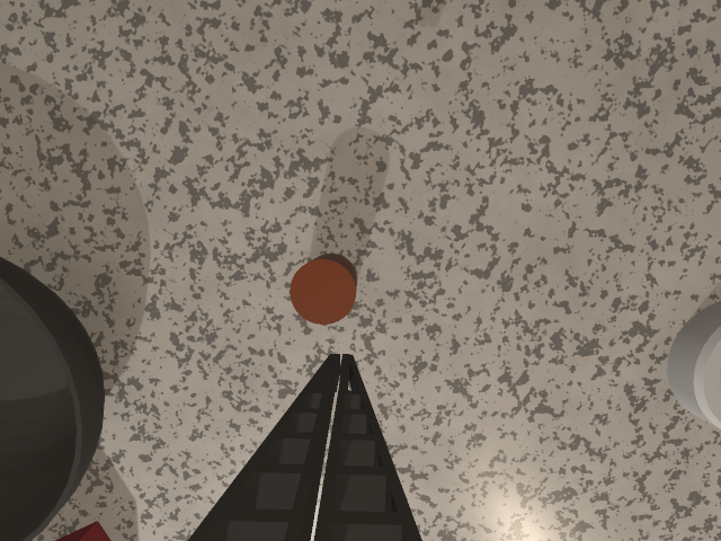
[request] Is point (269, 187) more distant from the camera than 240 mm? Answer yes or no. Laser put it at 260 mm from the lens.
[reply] Yes.
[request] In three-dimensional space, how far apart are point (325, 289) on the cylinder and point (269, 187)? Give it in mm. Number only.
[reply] 110
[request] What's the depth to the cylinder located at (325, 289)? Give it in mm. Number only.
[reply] 211
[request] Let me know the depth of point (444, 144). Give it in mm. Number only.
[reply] 255
